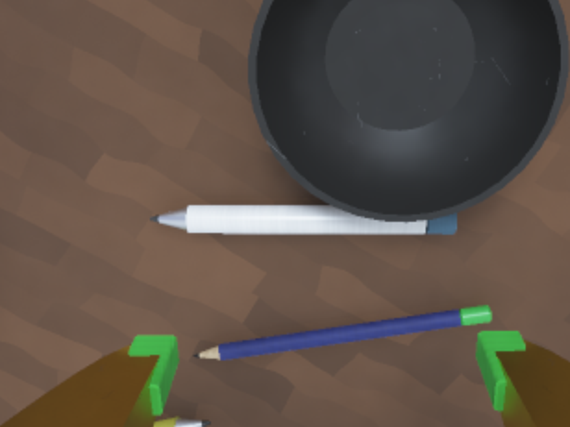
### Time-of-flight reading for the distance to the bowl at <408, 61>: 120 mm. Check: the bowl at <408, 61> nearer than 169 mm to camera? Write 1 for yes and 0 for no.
1

